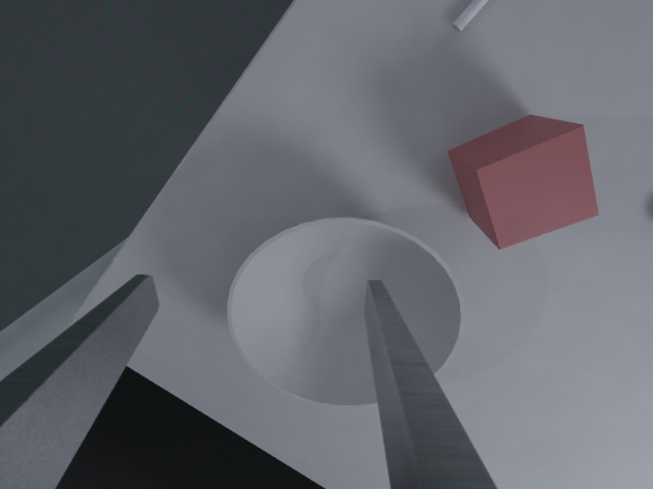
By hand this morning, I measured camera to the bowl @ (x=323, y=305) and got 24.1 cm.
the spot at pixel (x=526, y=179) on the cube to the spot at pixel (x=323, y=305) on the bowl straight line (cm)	14.6
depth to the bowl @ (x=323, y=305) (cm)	24.1
